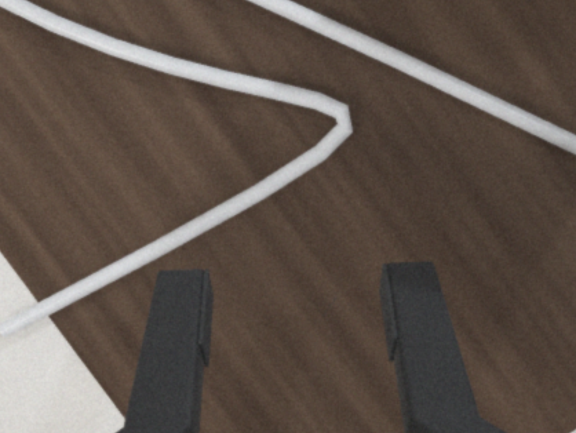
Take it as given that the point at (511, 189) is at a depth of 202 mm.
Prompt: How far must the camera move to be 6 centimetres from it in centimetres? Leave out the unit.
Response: 14.2

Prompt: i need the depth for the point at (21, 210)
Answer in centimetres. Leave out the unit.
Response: 21.4

